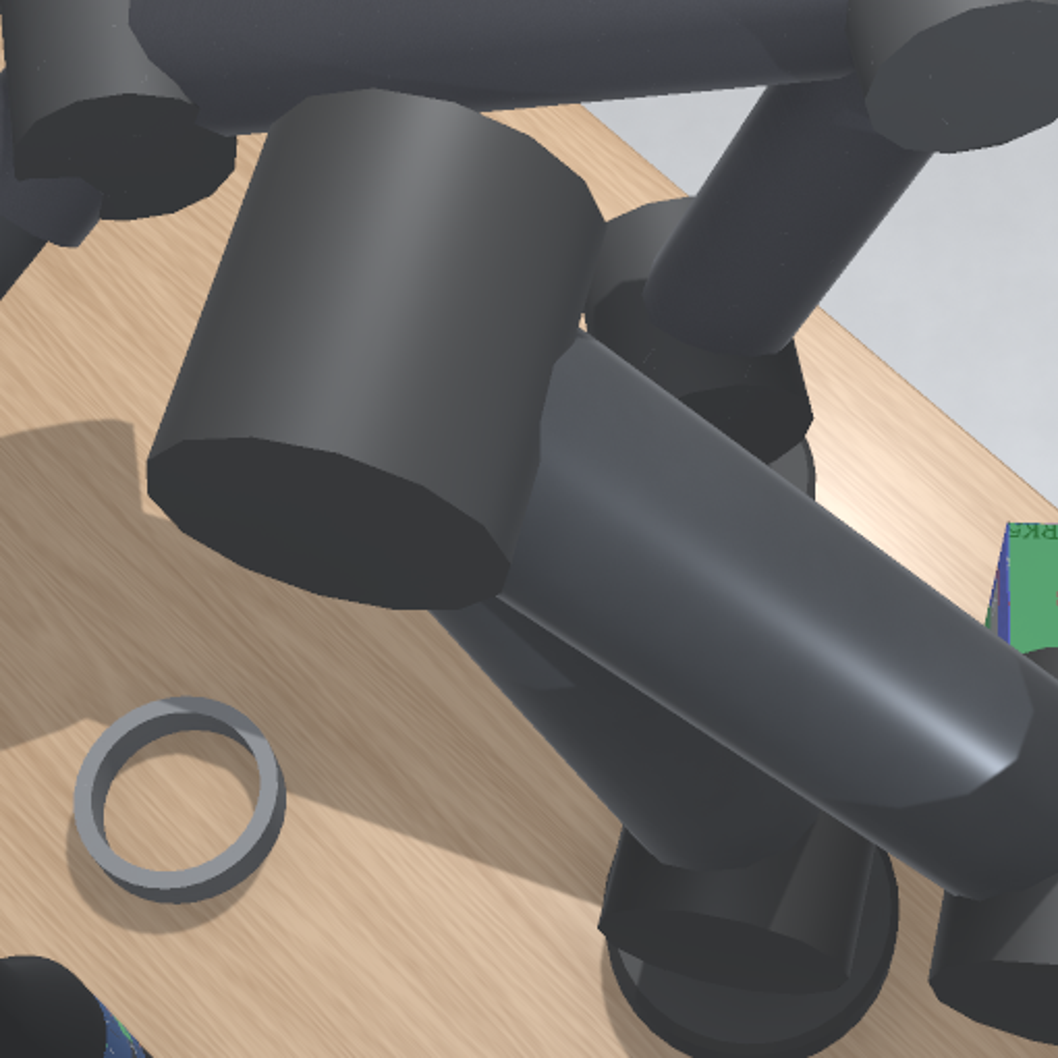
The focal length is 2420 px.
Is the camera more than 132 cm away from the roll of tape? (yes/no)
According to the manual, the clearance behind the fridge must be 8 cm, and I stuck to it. no
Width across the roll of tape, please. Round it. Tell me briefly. Looks like 9 cm.
